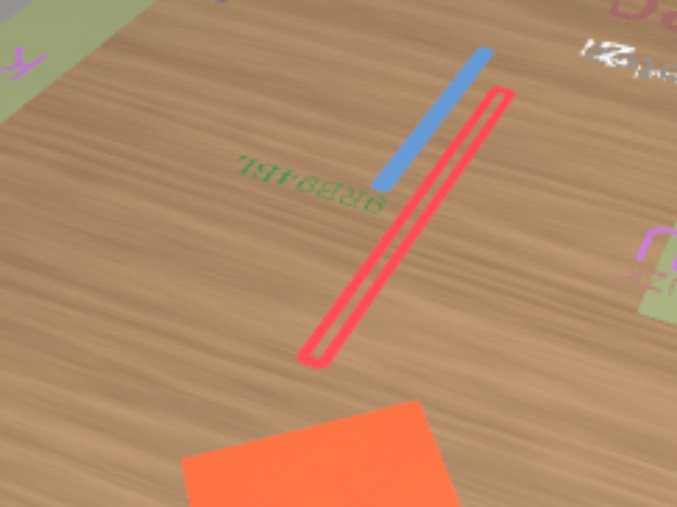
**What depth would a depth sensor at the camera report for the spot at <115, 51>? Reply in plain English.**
0.311 m, roughly.

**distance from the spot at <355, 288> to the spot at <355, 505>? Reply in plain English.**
Roughly 0.097 m in a straight line.

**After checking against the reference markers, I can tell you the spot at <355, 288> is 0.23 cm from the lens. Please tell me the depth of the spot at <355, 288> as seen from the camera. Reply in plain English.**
Roughly 0.235 m. The 0.23 cm figure must have the wrong number or unit.

